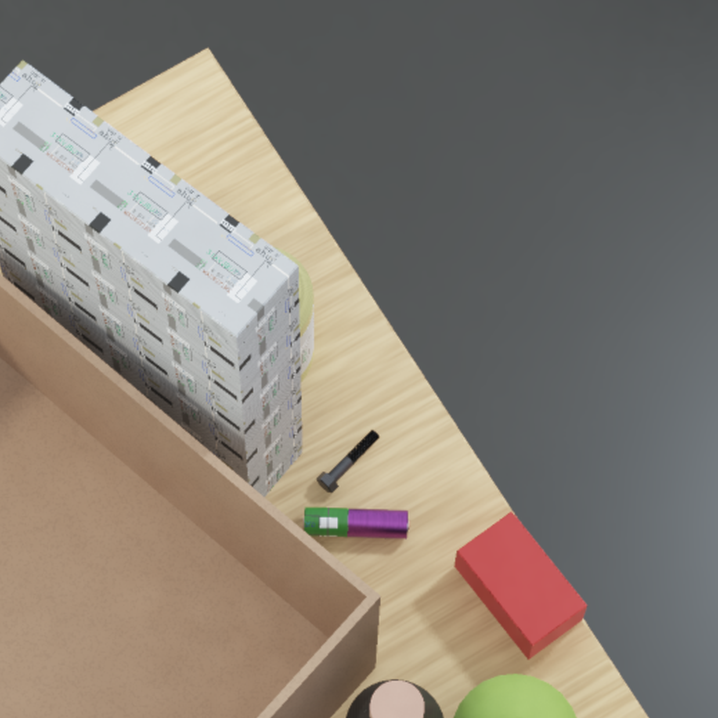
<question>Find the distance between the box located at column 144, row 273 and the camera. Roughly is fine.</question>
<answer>about 153 cm</answer>
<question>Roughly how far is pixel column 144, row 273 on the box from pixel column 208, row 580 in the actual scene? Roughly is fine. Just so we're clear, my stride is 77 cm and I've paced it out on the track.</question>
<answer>about 32 cm</answer>
